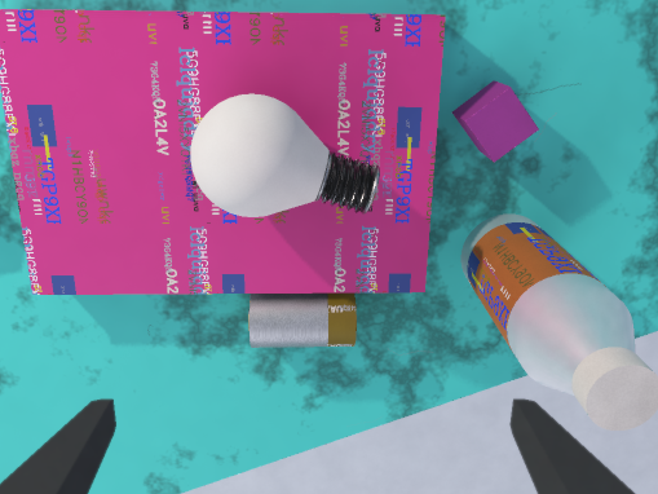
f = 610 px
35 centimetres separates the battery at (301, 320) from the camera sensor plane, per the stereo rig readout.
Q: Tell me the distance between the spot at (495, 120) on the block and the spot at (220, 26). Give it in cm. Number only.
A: 14.9
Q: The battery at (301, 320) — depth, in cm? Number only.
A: 35
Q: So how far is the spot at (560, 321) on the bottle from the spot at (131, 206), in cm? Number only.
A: 22.2
